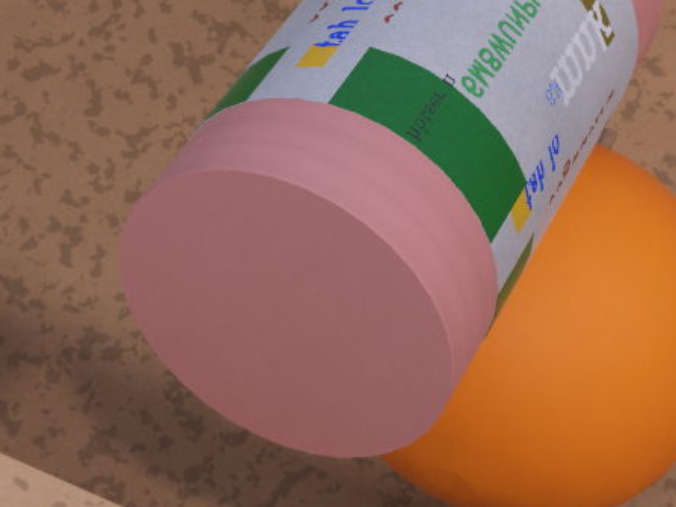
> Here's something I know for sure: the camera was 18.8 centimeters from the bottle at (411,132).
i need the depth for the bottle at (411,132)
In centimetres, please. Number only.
18.8
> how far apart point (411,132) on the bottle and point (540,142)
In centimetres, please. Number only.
1.9
